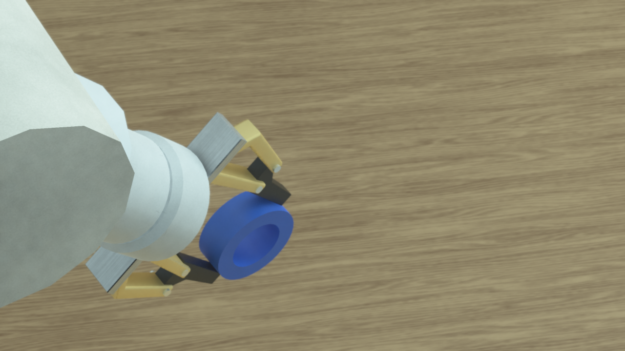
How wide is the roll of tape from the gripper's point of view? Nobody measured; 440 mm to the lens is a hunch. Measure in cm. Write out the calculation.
Distance from the camera: about 81.8 cm
Endpoints: (213, 266), (276, 204)
Size in the image = sqrt((276 - 213)^2 + (266 - 204)^2) = 88 px
Focal length: about 1480 px
Actual size = distance from the camera * size in the image / focal length = 81.8 * 88 / 1480 = 4.9 cm
